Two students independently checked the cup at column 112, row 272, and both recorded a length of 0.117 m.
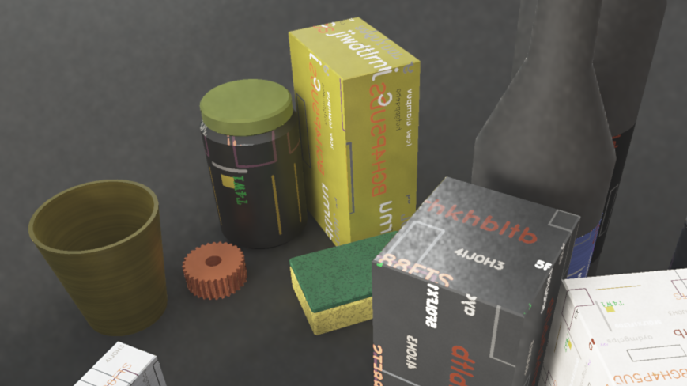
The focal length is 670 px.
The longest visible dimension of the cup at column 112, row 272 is 0.117 m.
